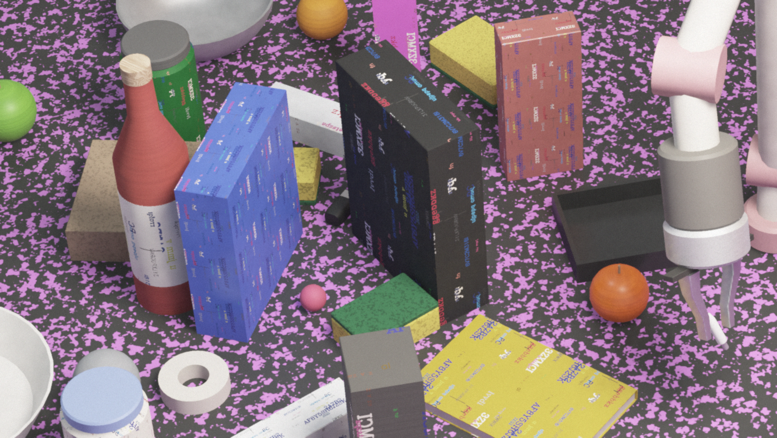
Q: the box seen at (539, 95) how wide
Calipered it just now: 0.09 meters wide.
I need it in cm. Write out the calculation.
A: Actual size = 9.0 cm (from the question)
Answer: 9.0 cm
